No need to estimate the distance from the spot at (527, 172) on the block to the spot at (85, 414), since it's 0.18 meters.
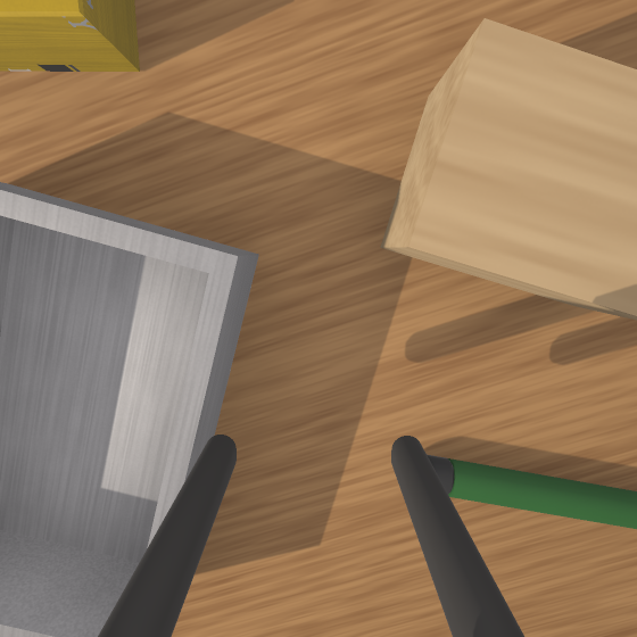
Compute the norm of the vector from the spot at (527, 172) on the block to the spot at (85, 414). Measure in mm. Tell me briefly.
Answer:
I get 180 millimetres.
